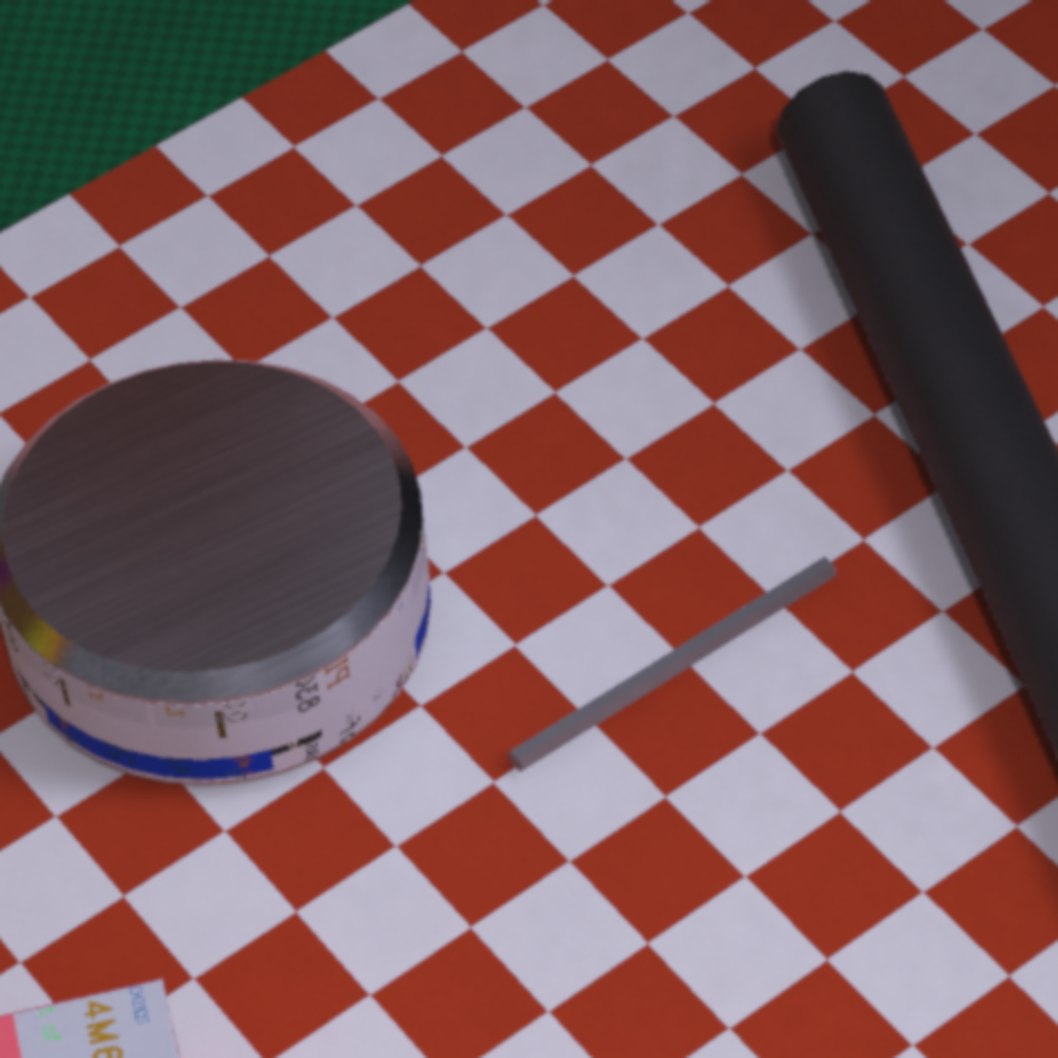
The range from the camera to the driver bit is 636 mm.
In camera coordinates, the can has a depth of 616 mm.
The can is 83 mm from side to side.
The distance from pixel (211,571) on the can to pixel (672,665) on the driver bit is 93 mm.
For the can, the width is 83 mm.
